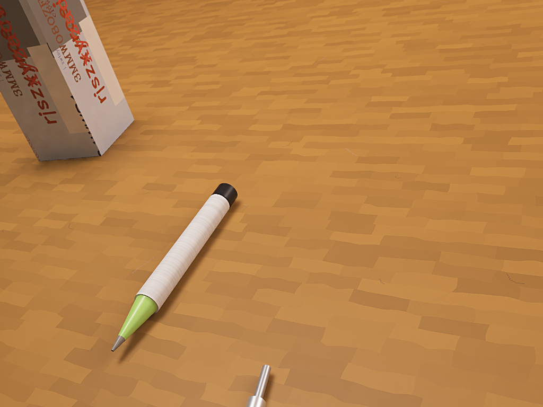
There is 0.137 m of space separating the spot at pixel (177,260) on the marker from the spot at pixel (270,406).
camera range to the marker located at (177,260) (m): 0.404
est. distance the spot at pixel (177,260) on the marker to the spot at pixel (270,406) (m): 0.137
